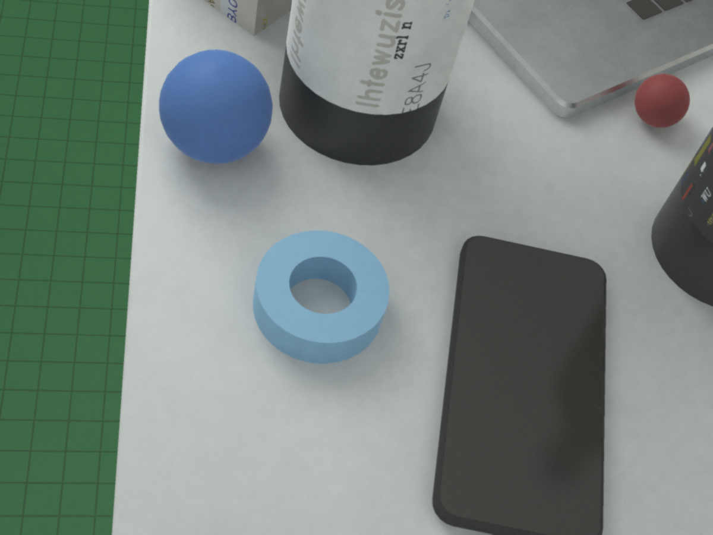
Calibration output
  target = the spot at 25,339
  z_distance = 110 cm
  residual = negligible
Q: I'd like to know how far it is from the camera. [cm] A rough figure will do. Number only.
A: 110
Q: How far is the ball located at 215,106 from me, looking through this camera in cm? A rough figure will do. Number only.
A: 40
